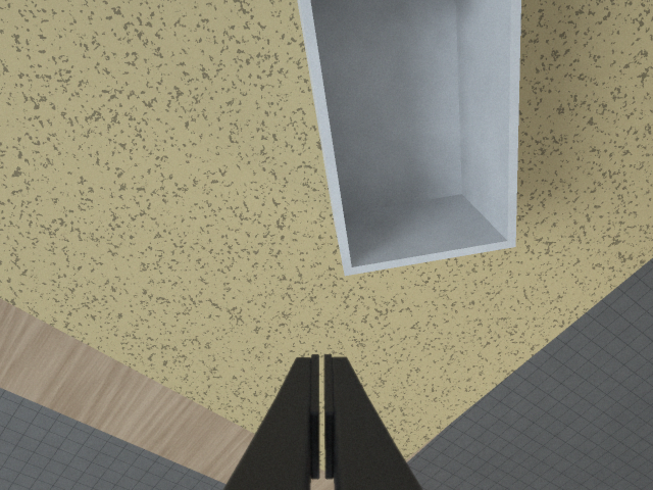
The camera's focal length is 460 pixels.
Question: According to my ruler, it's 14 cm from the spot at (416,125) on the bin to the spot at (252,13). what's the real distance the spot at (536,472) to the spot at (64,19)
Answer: 233 cm

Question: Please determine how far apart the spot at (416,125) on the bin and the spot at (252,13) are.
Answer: 14 cm

